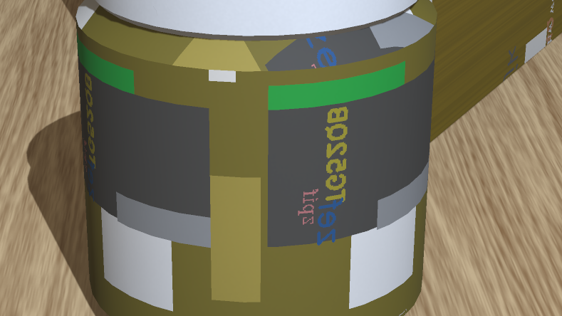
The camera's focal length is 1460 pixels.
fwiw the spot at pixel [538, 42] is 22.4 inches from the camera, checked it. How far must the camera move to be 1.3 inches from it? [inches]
That comes to 21.1 inches.
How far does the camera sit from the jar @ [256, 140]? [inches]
Depth: 12.9 inches.
